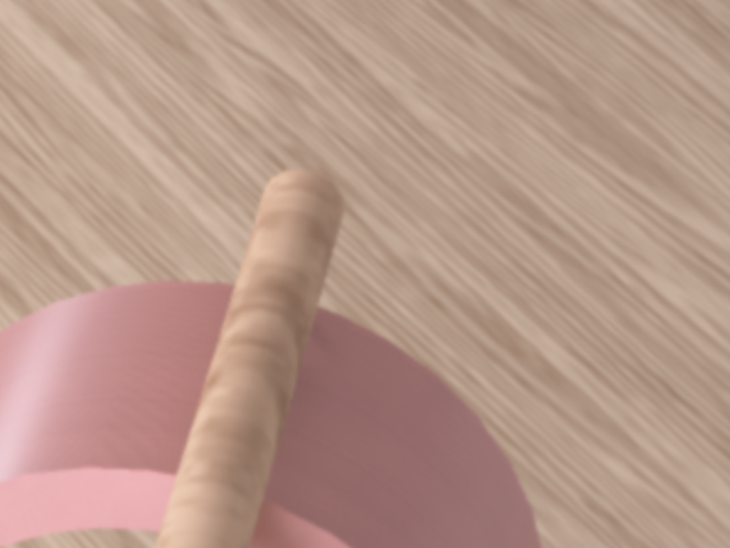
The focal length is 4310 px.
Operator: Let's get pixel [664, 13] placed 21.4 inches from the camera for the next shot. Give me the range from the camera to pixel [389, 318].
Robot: 110.3 inches
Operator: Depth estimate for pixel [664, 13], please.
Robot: 127.3 inches
